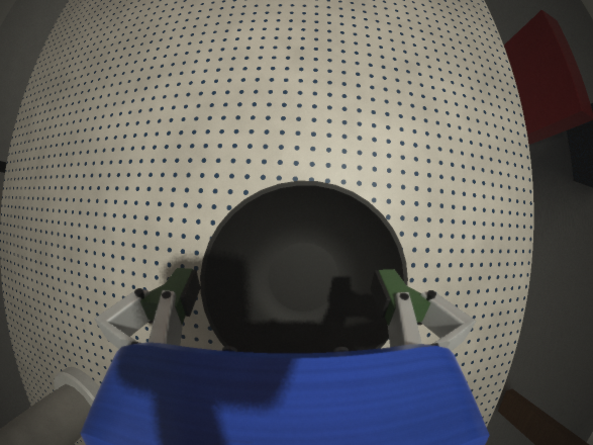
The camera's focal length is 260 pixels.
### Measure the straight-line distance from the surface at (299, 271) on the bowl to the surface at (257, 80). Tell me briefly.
Around 166 mm, point to point.

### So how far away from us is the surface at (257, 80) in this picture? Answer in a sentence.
The depth is 206 mm.

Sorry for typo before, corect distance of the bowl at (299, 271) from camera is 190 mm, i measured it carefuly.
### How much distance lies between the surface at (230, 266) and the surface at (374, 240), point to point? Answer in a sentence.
It comes to 98 mm.

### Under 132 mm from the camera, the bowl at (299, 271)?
nope

